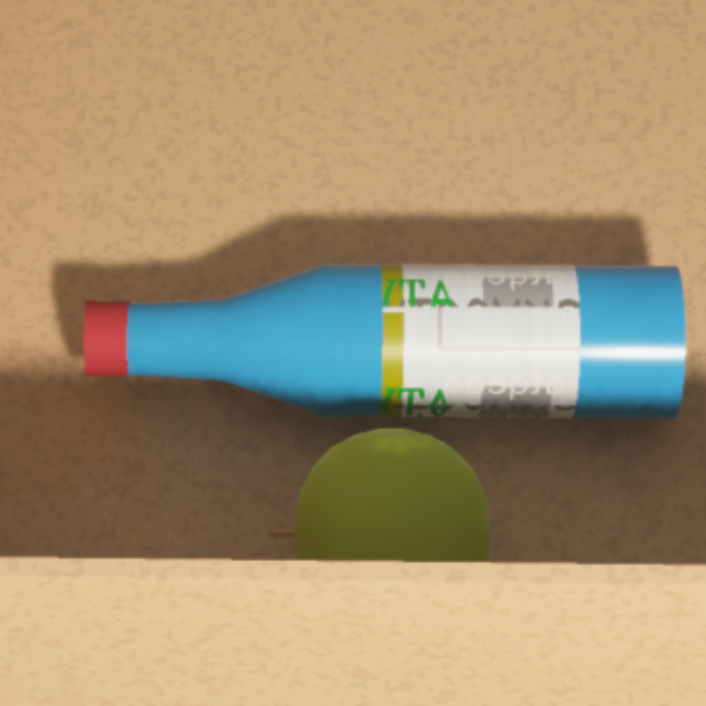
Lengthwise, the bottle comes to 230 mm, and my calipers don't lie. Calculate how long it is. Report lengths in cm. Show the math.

Physical size = 23.0 cm (from the question)
There's nothing to calculate: the length is 23.0 cm.
